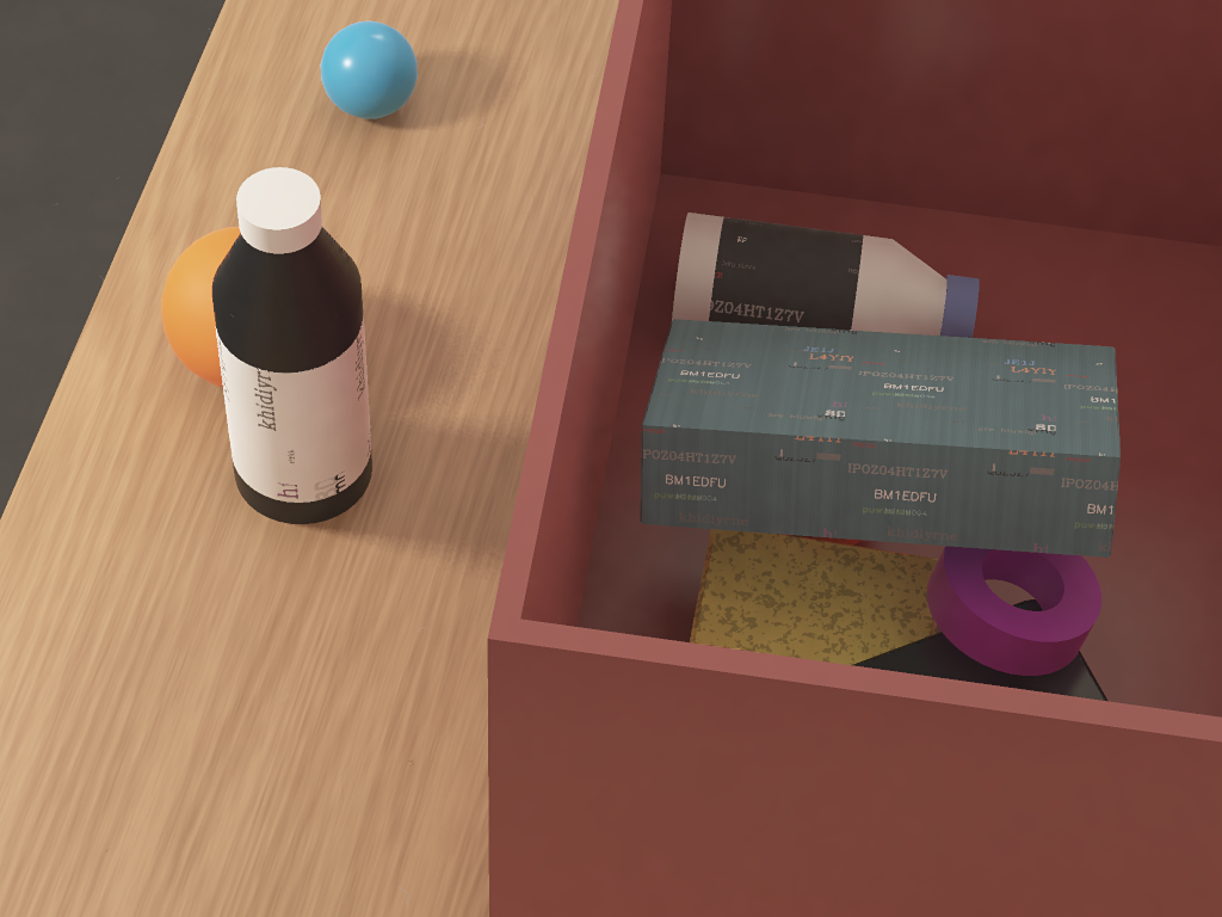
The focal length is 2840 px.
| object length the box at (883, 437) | 0.17 metres |
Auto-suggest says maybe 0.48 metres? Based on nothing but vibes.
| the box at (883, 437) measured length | 0.17 metres |
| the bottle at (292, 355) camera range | 1.05 metres |
